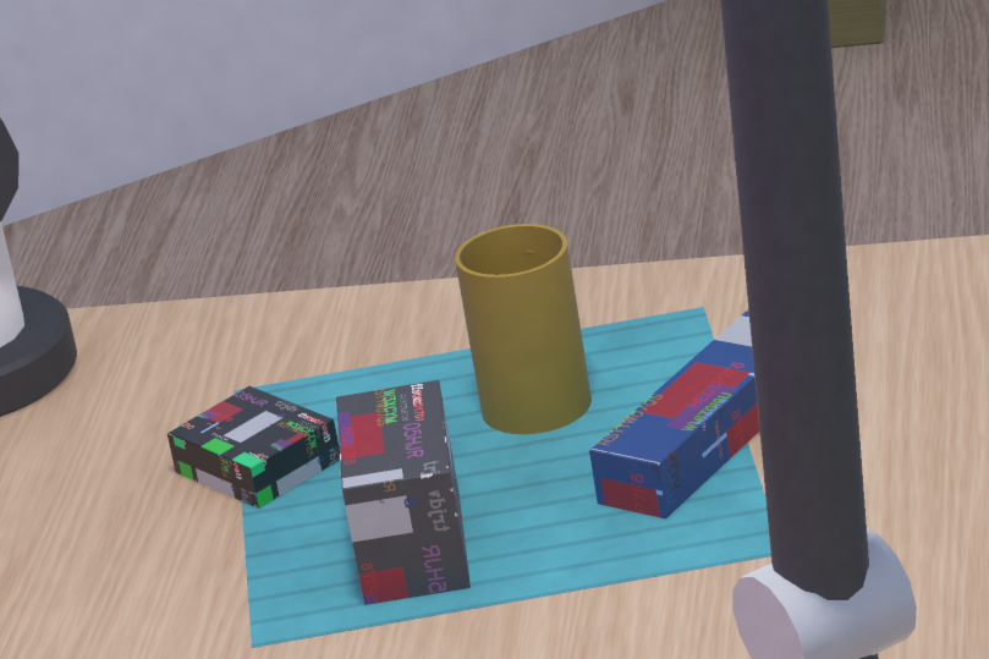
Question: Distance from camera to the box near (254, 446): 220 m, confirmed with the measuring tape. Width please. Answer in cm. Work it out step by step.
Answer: 220 m can't be right, so I'll go by the picture.
Depth: about 229.1 cm
Edge pixels: (195, 481), (314, 412)
Span in the image = sqrt((314 - 195)^2 + (481 - 412)^2) = 138 px
Focal length: about 3610 px
Actual span = depth * span in the image / focal length = 229.1 * 138 / 3610 = 8.8 cm
